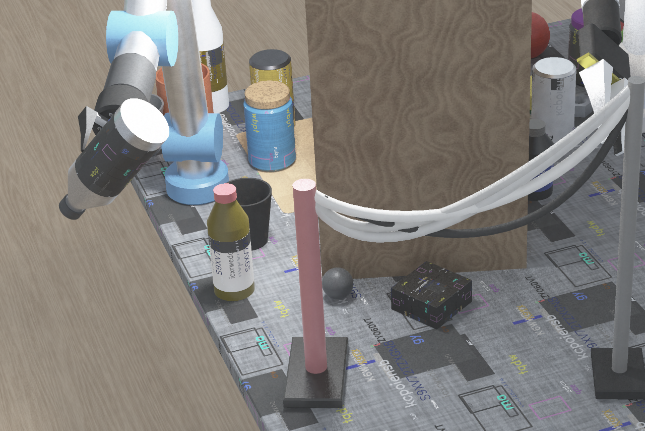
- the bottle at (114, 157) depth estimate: 6 ft
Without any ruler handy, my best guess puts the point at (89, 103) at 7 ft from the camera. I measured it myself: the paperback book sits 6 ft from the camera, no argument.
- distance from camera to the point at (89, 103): 13 ft
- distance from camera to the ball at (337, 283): 7 ft
